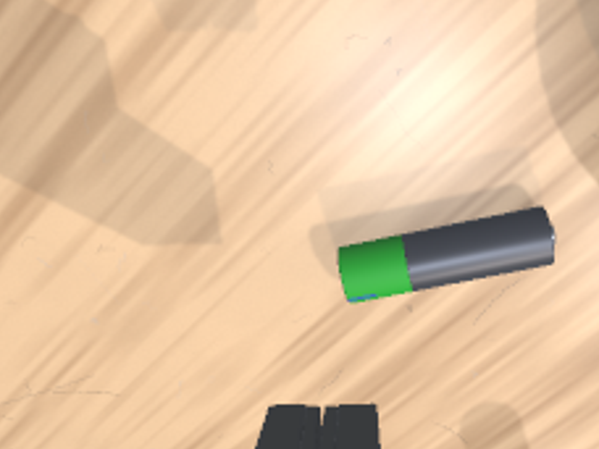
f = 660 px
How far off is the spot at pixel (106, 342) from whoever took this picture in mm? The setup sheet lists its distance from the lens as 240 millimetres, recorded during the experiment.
240 millimetres

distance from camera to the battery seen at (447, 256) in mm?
Roughly 195 millimetres

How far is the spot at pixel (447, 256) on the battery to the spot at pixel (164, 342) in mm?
Roughly 107 millimetres

